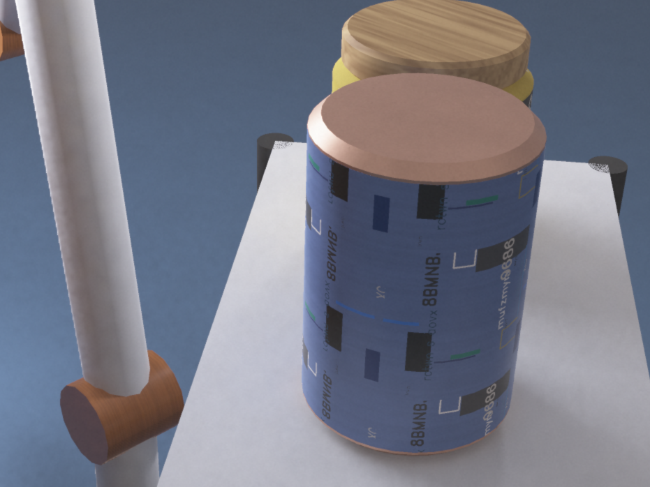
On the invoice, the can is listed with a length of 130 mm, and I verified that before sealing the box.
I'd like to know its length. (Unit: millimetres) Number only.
130
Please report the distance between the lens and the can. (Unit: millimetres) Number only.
364
